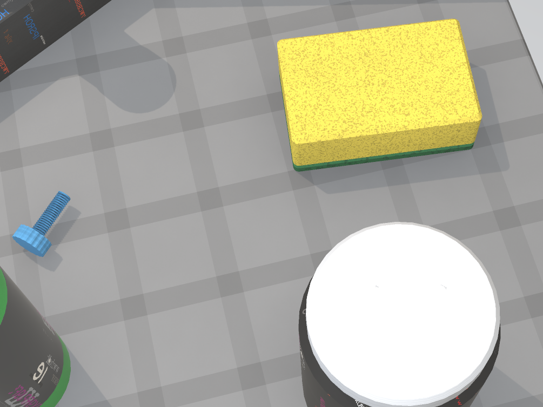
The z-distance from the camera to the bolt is 49.7 cm.
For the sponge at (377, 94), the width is 7.4 cm.
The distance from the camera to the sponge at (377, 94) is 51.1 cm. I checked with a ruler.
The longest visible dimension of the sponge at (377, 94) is 10.4 cm.
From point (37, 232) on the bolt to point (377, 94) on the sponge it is 19.4 cm.
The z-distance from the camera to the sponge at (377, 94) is 51.1 cm.
